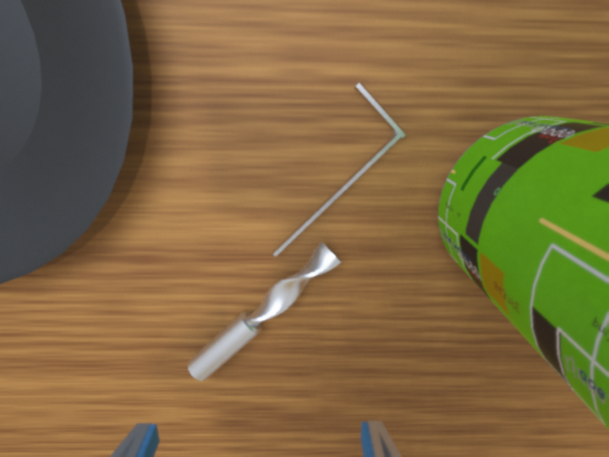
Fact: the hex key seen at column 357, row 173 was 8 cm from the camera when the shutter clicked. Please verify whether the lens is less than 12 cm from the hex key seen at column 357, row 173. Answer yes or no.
Yes.
